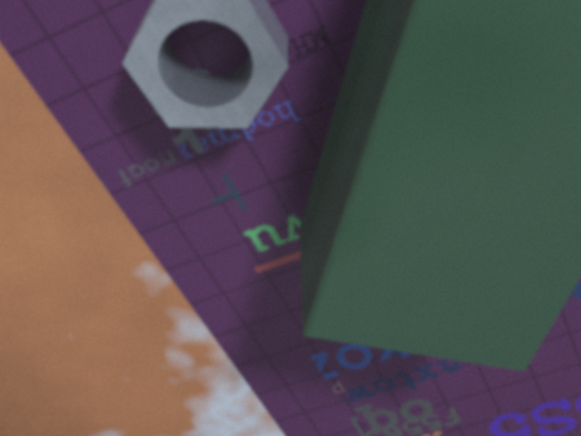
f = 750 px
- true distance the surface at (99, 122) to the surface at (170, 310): 5.5 centimetres.
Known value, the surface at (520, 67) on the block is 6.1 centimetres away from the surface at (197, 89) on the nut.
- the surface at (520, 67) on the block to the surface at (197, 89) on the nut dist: 6.1 centimetres.
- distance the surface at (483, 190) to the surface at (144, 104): 7.1 centimetres.
